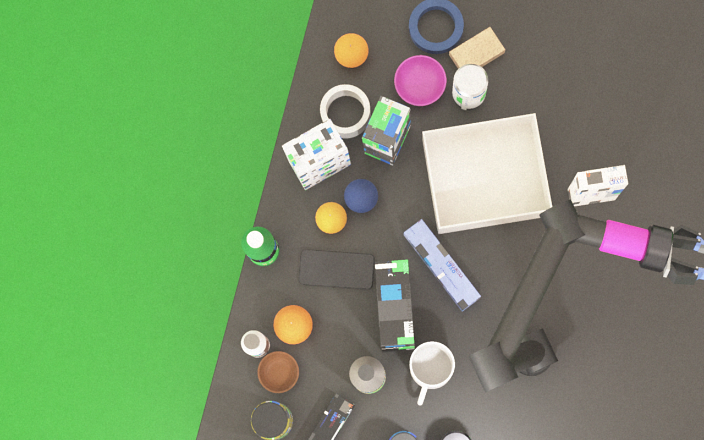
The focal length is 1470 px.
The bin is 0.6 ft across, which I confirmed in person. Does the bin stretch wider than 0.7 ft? No.
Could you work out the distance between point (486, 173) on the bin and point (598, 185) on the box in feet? 0.7 ft.
